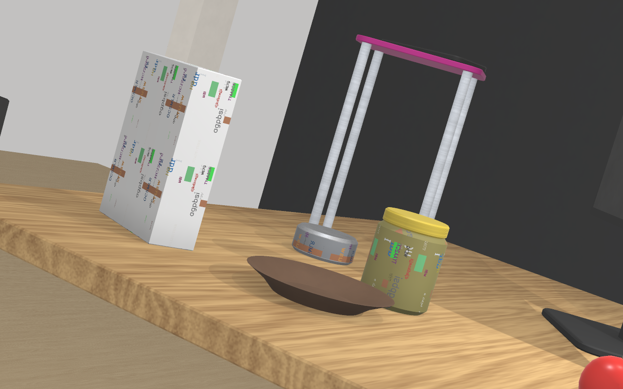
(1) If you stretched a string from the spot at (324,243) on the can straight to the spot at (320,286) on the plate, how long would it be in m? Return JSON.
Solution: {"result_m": 0.209}
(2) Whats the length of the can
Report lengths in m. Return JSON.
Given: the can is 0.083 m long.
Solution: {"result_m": 0.083}
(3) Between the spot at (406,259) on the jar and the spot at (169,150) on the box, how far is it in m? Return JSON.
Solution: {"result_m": 0.286}
